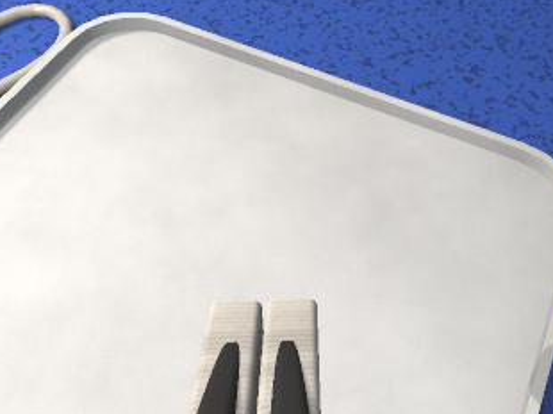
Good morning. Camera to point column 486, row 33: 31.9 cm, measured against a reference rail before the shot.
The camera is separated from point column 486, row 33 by 31.9 cm.
